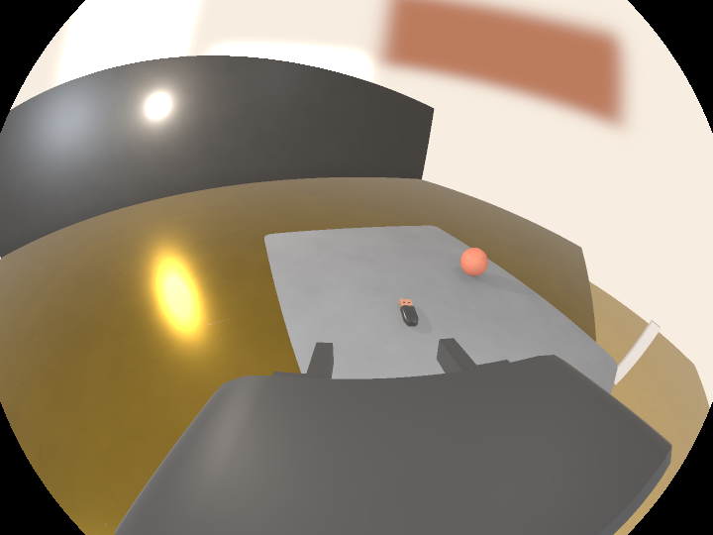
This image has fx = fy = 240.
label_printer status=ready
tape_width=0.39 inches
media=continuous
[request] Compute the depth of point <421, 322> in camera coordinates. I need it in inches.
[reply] Around 8 inches.
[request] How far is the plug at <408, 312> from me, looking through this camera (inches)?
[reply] Around 8 inches.
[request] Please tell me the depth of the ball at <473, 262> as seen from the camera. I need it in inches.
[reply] Around 11 inches.
